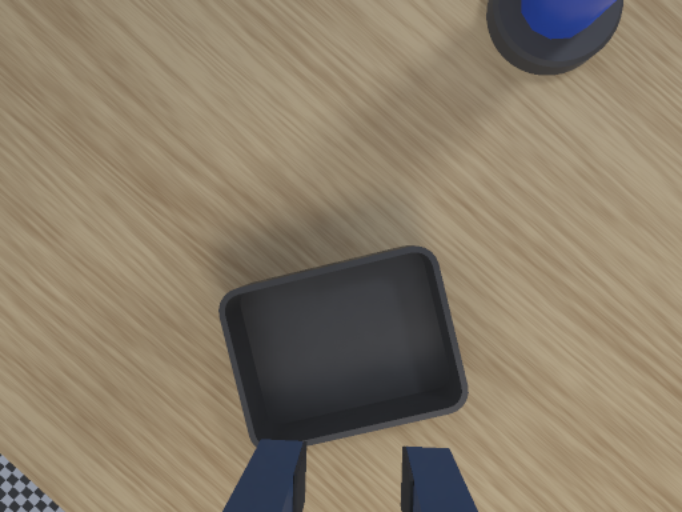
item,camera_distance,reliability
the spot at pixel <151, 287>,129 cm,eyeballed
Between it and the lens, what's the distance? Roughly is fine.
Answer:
about 37 cm
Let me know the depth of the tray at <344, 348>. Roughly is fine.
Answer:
about 36 cm
